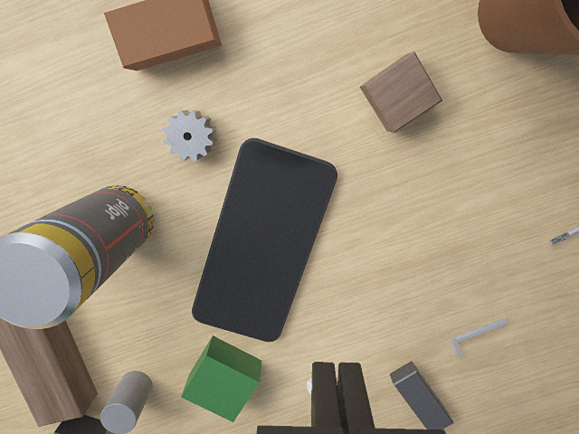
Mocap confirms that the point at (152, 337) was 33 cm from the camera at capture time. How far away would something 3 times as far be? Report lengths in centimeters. 99 centimetres
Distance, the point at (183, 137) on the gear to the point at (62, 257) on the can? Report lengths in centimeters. 11.2 centimetres
